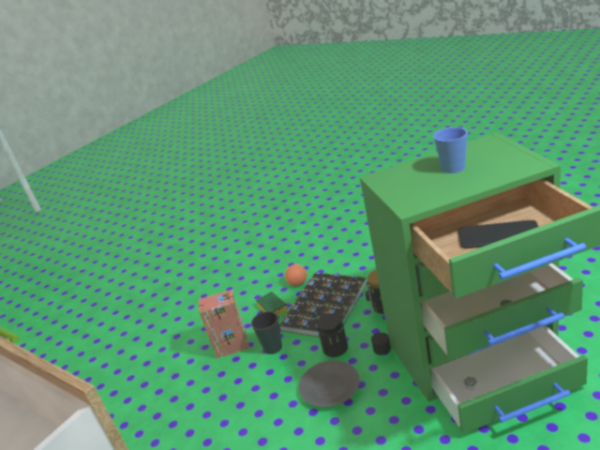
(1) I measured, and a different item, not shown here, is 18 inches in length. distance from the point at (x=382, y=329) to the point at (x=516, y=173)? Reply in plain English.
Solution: I get 23.2 inches.
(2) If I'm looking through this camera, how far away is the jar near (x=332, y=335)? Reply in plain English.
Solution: Somewhere near 55.7 inches.
